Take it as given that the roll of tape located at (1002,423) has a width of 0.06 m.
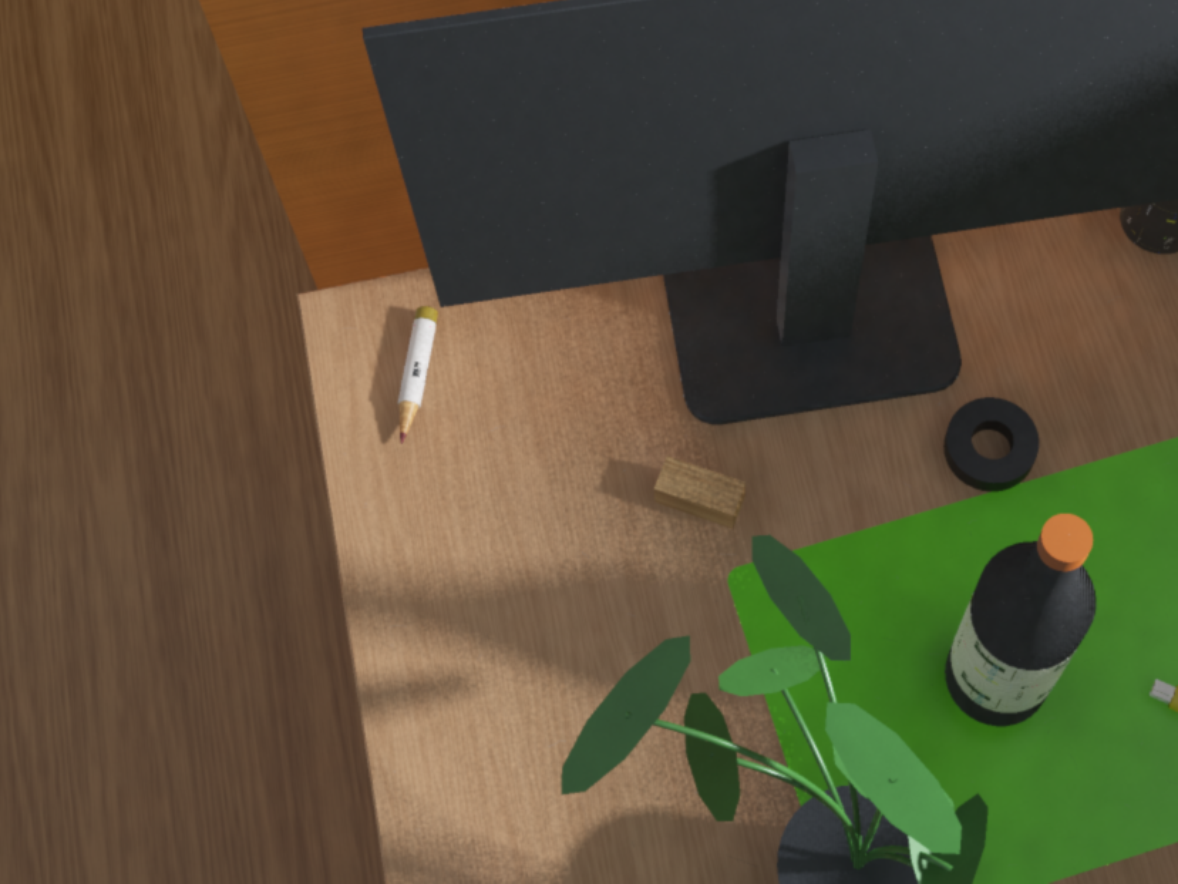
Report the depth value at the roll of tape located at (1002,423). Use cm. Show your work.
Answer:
Physical size = 6.0 cm (as stated)
Edge pixels: (948, 430), (1034, 459)
Apparent size = √((1034 − 948)² + (459 − 430)²) = 91 px
Focal length ≈ 1900 px
Distance = focal length × physical size ÷ apparent size = 1900 × 6.0 ÷ 91 = 125.3 cm
